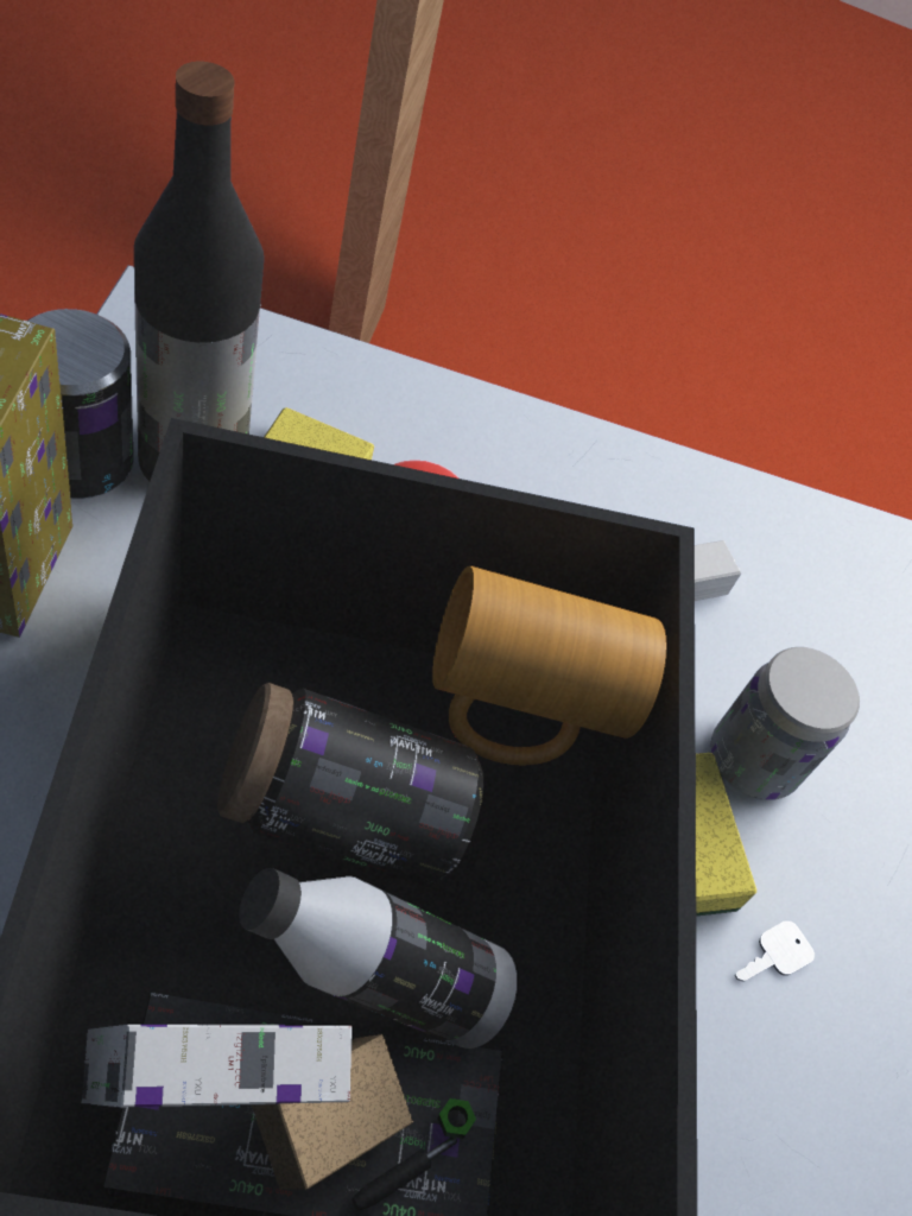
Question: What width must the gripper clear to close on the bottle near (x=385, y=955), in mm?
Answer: The bottle near (x=385, y=955): about 53 millimetres.

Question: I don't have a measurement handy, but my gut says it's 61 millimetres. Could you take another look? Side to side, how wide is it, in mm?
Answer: About 53 millimetres.

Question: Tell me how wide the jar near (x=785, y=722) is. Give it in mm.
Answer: My estimate is 64 millimetres.

